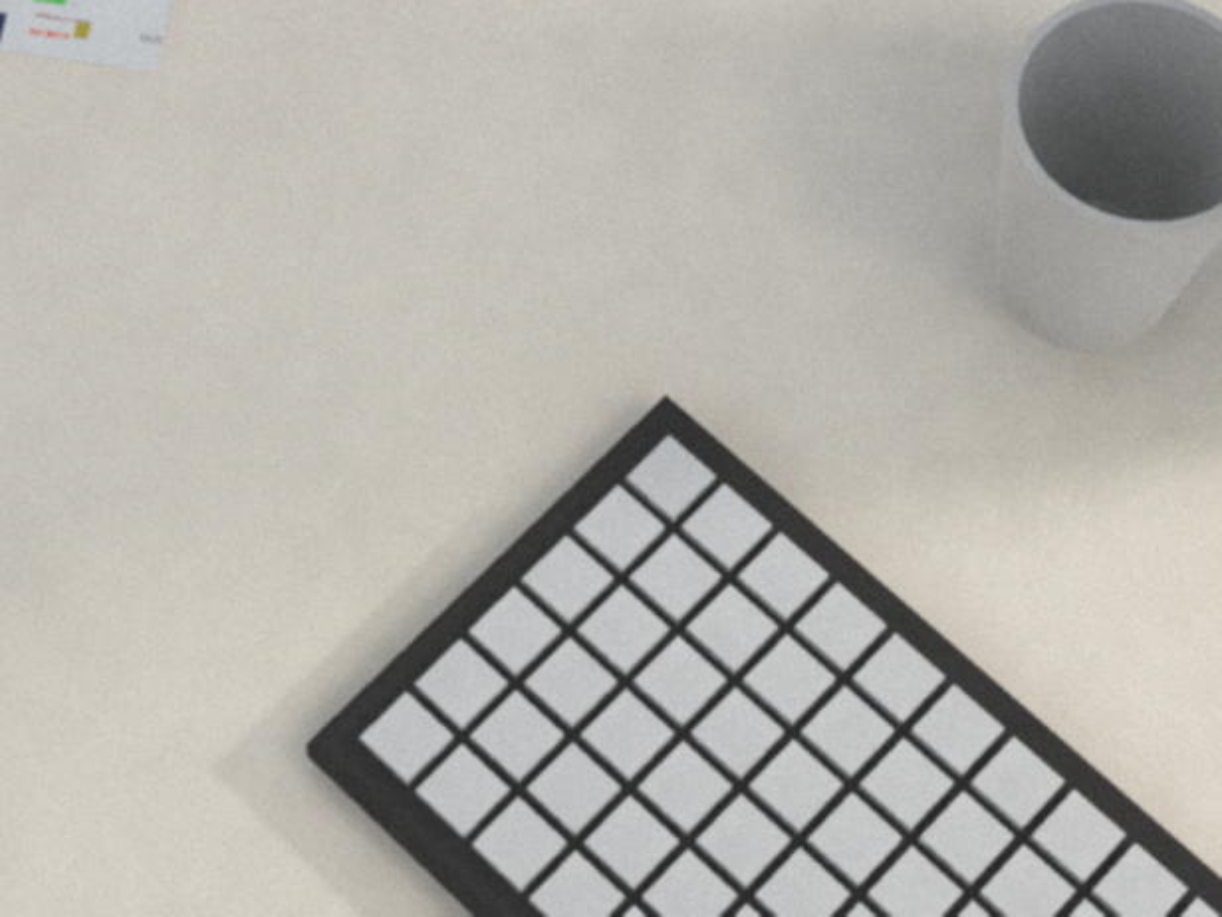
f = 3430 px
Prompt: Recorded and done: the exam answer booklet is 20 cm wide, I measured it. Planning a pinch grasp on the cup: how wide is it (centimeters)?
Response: Approx. 6.3 cm.

